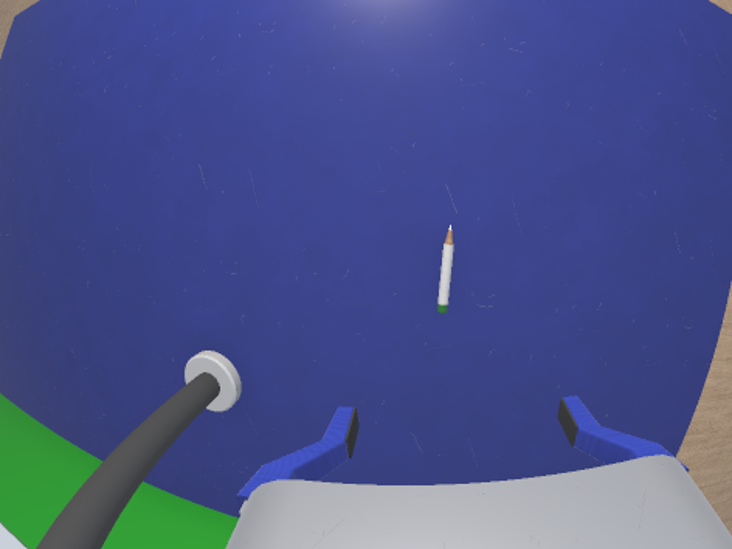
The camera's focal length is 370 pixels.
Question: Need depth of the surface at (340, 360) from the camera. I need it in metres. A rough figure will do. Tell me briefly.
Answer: Looks like 0.46 m.

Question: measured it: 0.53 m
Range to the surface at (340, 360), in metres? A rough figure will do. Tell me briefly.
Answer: From what you told me, 0.53 m.

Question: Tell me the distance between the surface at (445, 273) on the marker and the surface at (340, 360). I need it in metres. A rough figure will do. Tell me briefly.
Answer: 0.2 m

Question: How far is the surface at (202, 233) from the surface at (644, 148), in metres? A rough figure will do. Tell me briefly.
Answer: I get 0.69 m.

